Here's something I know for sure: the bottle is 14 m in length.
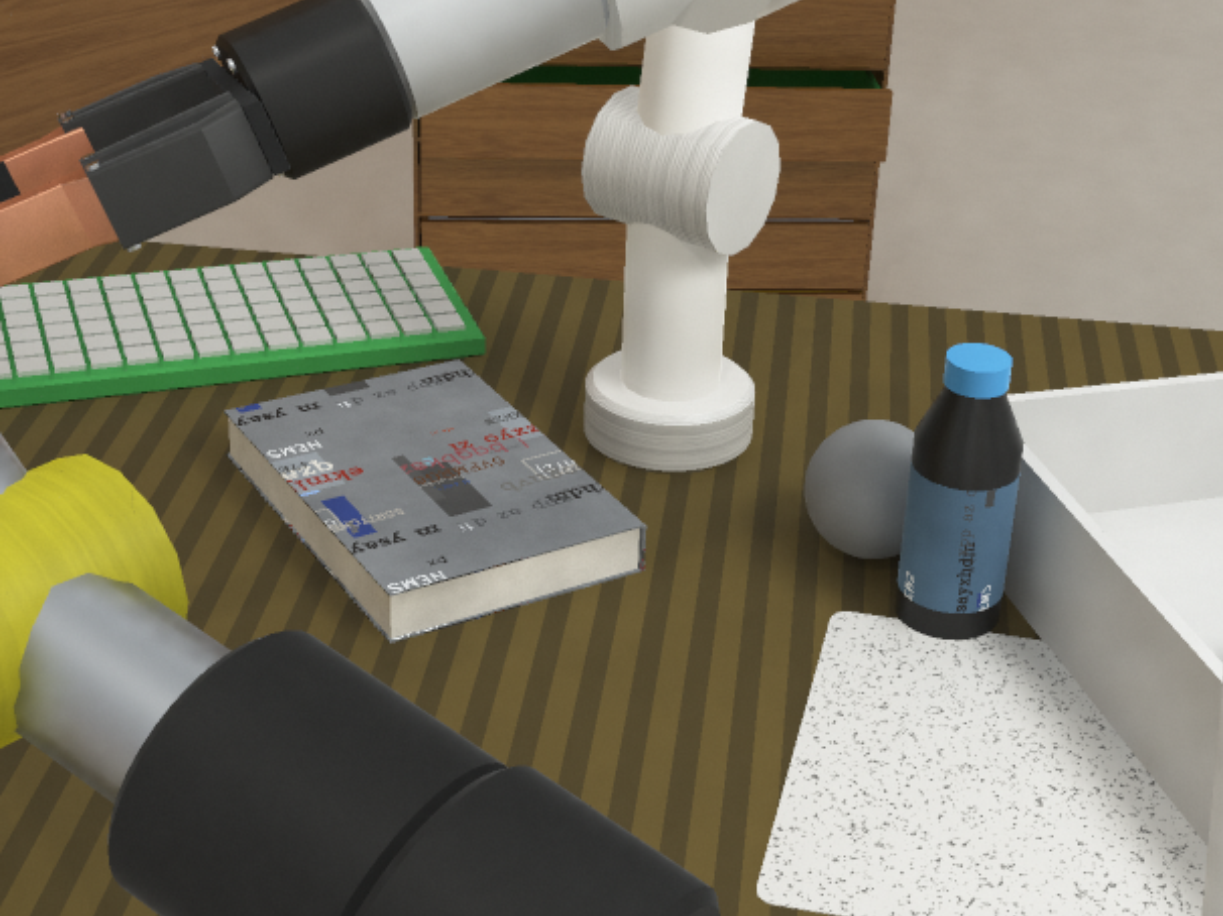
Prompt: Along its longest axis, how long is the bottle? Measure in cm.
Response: 14 m can't be right. It looks like about 14.2 centimeters.

